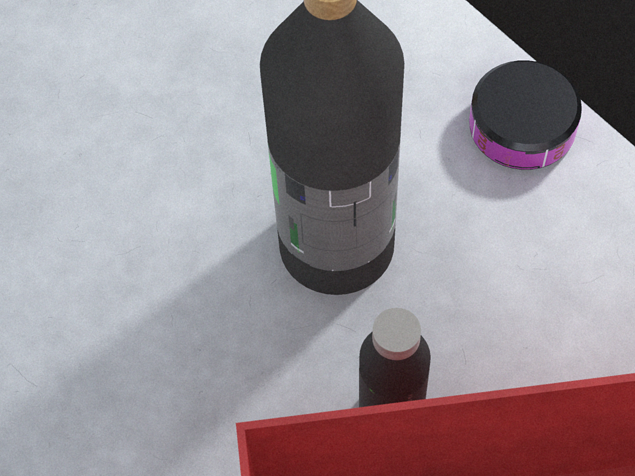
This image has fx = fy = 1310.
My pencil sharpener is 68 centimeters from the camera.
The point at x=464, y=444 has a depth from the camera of 83 centimeters.
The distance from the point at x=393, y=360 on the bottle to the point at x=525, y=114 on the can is 28 centimeters.
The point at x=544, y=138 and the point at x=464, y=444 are 28 centimeters apart.
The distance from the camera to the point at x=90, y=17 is 111 centimeters.
